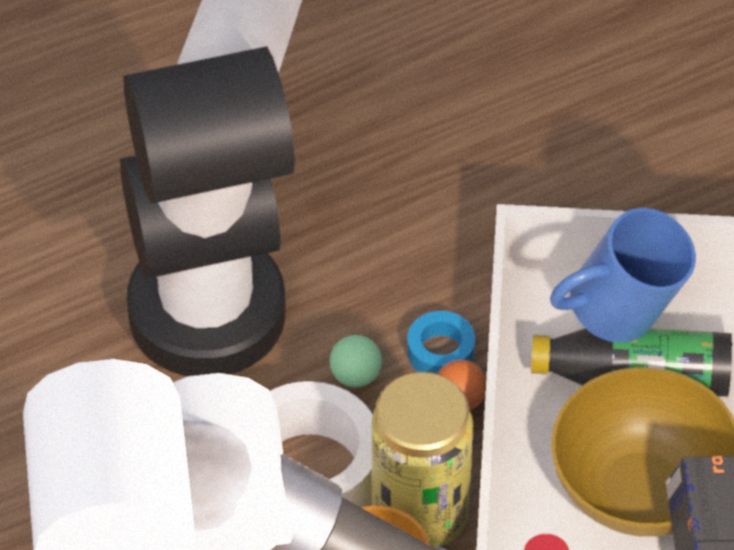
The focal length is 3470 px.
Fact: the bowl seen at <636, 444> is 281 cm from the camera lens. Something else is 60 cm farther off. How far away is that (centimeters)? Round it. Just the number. 341
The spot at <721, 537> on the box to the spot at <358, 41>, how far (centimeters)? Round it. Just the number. 66
